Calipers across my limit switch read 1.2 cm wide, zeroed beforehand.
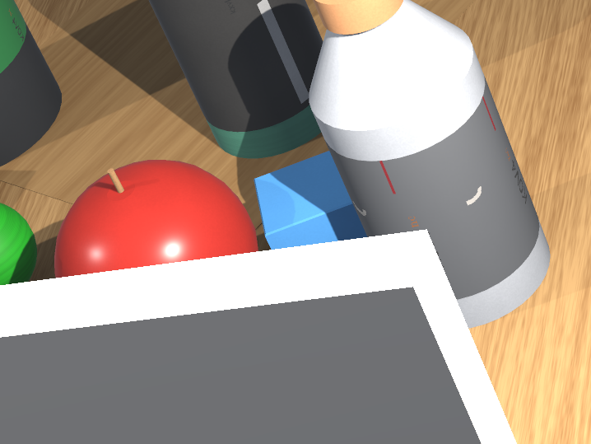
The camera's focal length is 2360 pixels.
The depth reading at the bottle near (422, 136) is 81.1 cm.
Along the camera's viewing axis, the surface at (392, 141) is 81.2 cm out.
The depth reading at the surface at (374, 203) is 83.6 cm.
